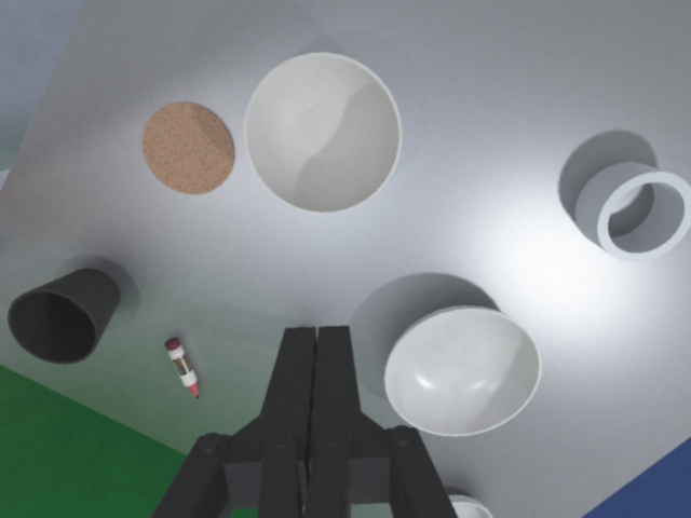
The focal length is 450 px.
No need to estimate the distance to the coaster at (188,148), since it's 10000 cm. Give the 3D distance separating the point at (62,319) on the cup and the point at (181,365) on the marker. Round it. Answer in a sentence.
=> It comes to 14 cm.
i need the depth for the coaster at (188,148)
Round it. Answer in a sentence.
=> 10000 cm can't be right. It looks like about 47 cm.
